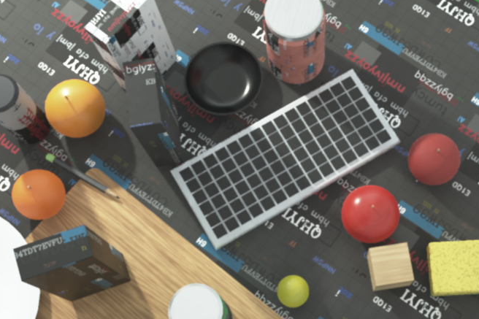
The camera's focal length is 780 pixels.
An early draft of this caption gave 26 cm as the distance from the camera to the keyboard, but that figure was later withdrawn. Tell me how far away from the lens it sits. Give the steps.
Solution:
Actual size ≈ 12.8 cm
Edges: (263, 119), (308, 195)
Apparent size = √((308 - 263)² + (195 - 119)²) = 88 px
Distance = focal length × actual size / apparent size = 780 × 12.8 / 88 = 113.5 cm
